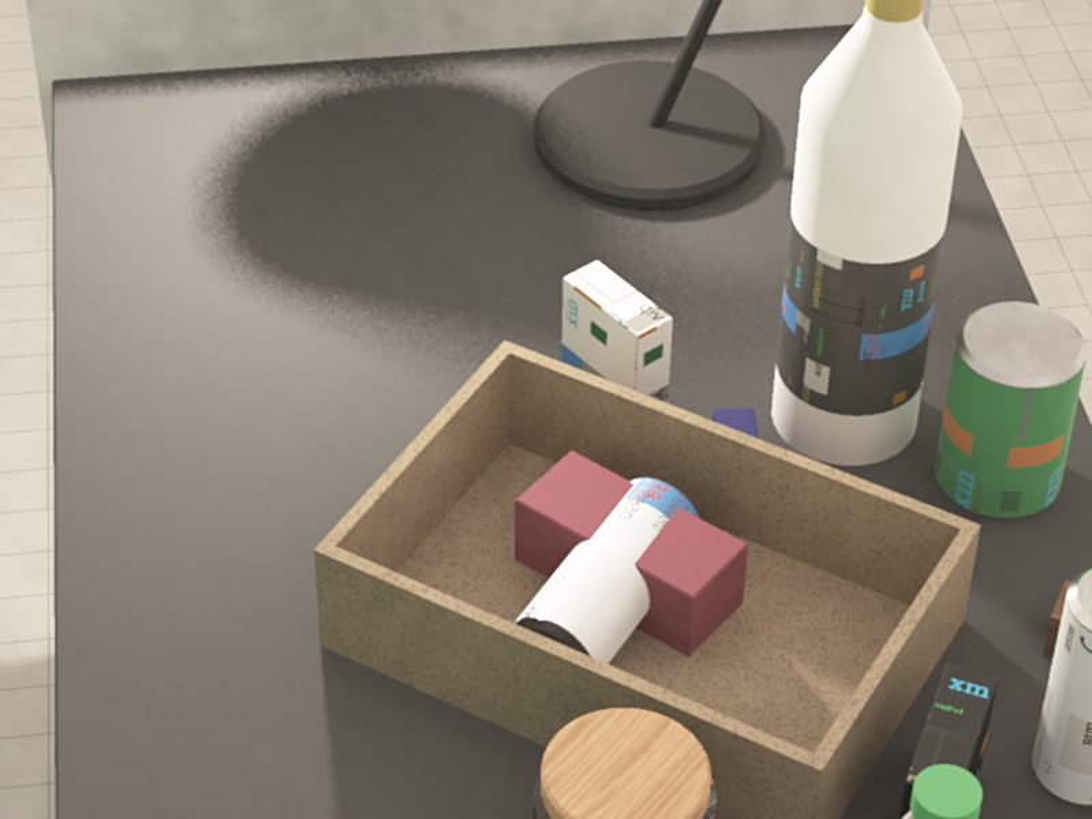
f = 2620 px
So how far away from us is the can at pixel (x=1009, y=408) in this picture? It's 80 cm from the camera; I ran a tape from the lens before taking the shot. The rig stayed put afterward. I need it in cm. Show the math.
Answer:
Distance from the camera ≈ 80.0 cm (your figure)
No estimate is needed, so the answer is 80.0 cm.
